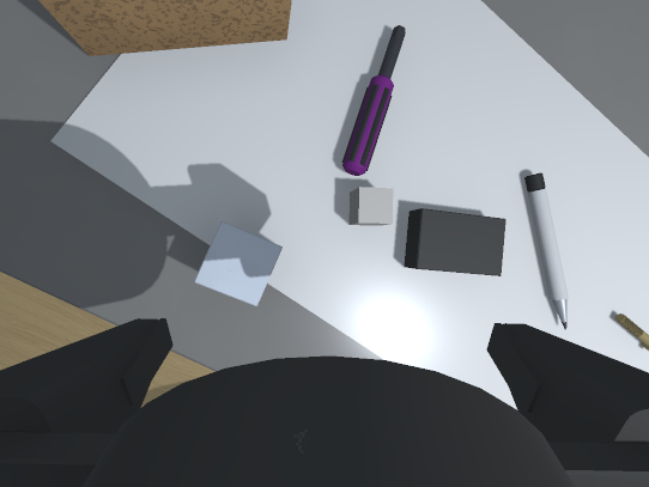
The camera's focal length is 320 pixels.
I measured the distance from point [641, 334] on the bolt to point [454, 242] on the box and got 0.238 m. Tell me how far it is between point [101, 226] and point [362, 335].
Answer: roughly 0.229 m
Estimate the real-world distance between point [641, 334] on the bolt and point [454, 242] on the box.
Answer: 0.238 m
